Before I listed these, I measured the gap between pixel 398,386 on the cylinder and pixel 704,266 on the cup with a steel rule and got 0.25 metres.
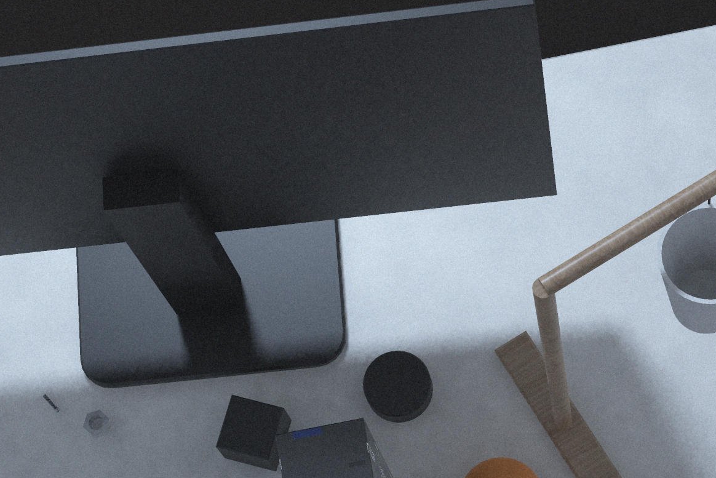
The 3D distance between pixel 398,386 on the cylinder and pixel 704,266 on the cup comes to 0.25 metres.
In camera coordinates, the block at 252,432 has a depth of 1.39 metres.
